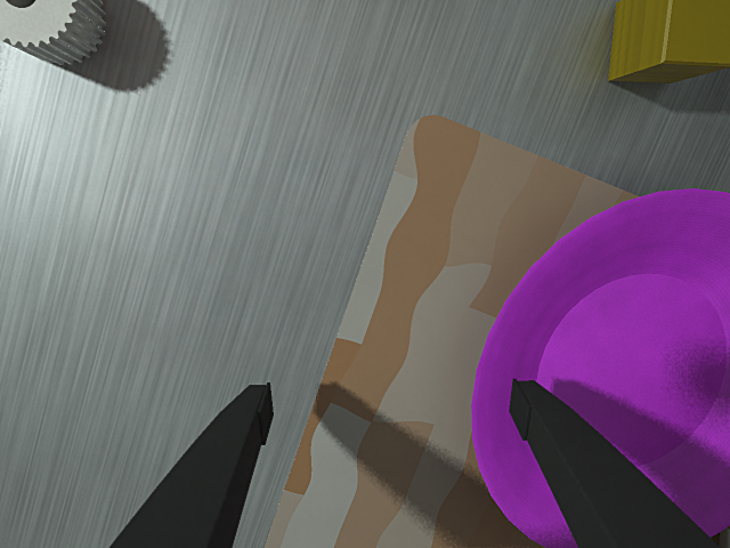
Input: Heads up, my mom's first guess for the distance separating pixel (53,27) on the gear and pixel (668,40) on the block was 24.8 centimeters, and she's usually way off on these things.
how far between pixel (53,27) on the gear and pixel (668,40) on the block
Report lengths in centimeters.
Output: My estimate is 20.9 centimeters.
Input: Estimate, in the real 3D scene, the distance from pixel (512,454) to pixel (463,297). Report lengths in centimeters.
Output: ~7.7 centimeters
